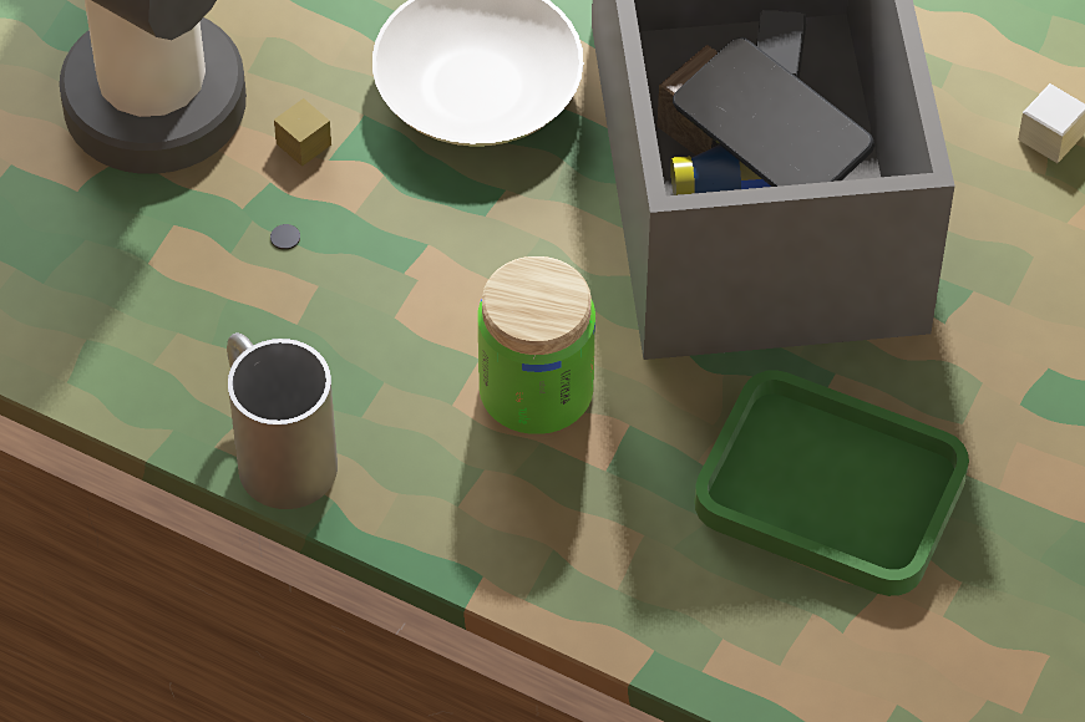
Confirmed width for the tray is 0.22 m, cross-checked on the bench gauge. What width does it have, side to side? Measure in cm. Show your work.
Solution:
Physical span ~ 22.0 cm (given)
Answer: 22.0 cm
